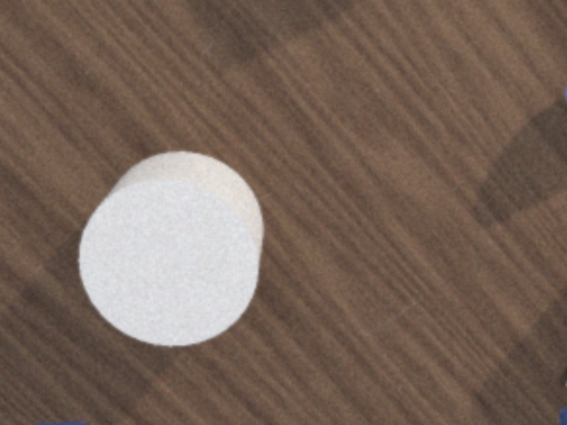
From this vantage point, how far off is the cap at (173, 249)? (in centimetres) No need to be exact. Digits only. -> 23
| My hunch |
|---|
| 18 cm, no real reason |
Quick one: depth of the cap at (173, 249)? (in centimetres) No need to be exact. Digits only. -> 23
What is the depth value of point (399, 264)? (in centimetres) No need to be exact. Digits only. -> 26
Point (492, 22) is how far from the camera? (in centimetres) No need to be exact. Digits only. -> 24
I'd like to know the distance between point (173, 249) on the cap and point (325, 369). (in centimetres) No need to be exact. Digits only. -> 7
